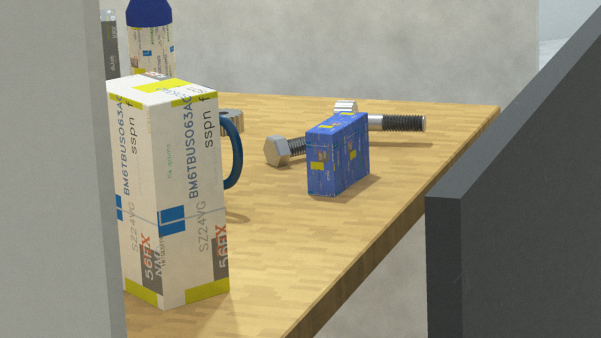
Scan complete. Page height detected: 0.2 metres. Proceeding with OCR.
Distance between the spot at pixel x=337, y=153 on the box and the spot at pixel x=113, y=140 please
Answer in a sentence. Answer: Measured point to point, the spot at pixel x=337, y=153 on the box and the spot at pixel x=113, y=140 are 0.32 metres apart.
